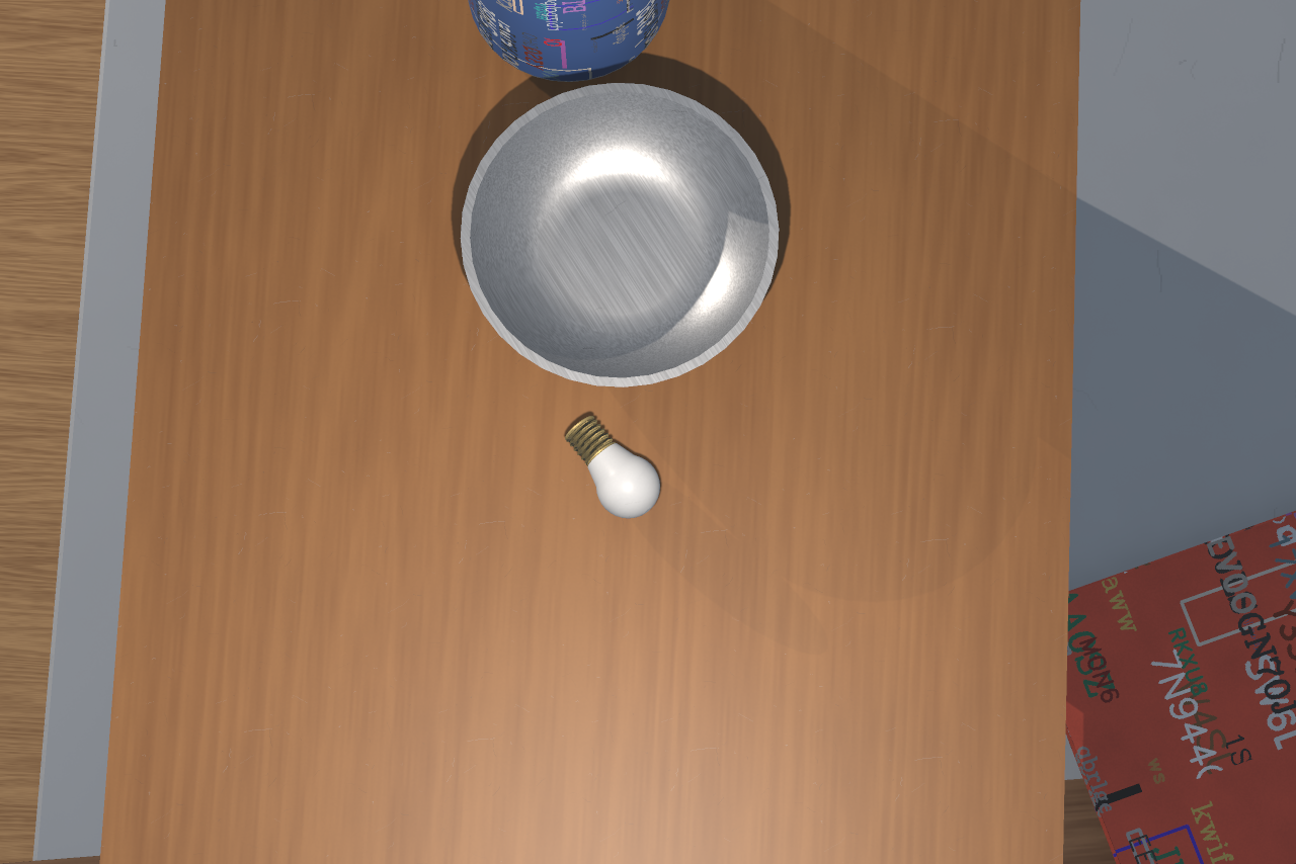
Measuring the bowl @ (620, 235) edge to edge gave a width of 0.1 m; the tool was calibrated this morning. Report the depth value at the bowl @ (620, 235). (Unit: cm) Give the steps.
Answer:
Actual size = 10.0 cm (as stated)
Edges: (461, 235), (778, 235)
Apparent size = 778 - 461 = 317 px
Focal length ~ 4340 px
Depth = focal length * actual size / apparent size = 4340 * 10.0 / 317 = 136.9 cm
